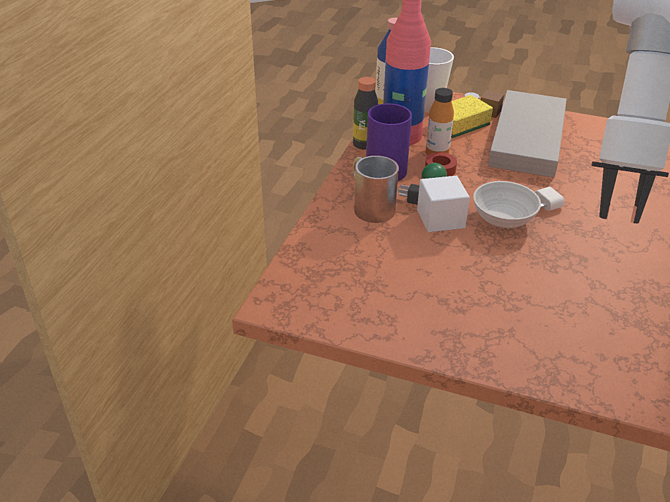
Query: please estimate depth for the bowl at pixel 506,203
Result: 1.189 meters
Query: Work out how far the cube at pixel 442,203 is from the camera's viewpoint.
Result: 1.108 meters
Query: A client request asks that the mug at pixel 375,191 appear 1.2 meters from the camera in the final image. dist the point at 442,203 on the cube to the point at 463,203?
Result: 0.033 meters
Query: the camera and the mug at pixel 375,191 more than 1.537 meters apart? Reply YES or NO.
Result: NO
